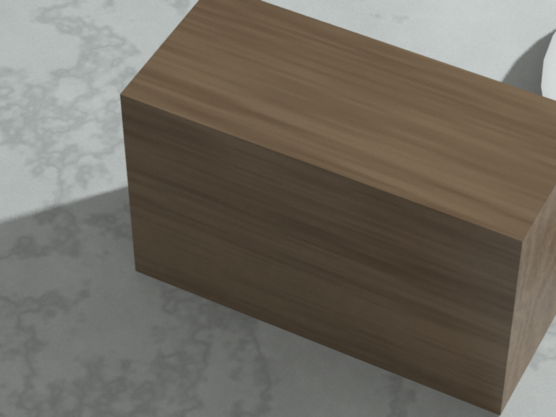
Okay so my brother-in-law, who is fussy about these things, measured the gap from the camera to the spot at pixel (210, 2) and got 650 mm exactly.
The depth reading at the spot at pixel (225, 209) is 633 mm.
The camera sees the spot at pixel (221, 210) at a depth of 635 mm.
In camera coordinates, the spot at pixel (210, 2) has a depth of 650 mm.
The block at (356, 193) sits 597 mm from the camera.
